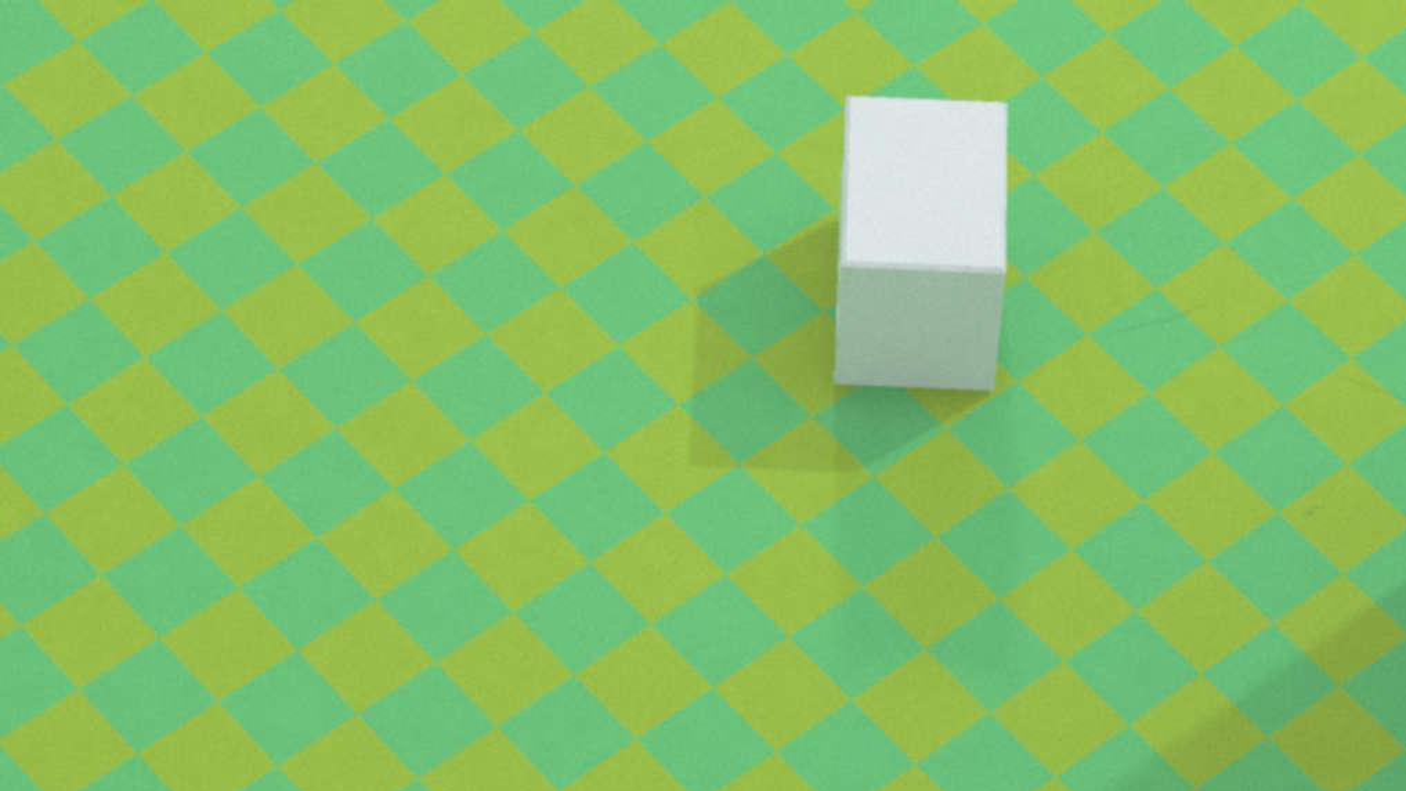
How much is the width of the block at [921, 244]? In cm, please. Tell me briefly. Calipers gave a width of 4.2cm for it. The block at [921, 244] measures 4.2cm across.
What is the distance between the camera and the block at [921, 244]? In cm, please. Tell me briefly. The depth of the block at [921, 244] is 138.5cm.
